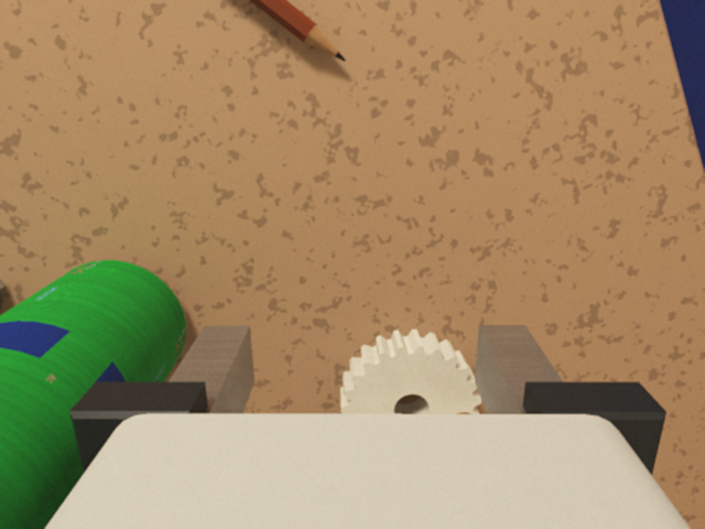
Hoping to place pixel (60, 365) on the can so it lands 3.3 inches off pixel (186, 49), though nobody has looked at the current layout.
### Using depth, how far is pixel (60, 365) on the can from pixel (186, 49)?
4.3 inches

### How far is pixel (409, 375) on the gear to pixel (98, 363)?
4.3 inches

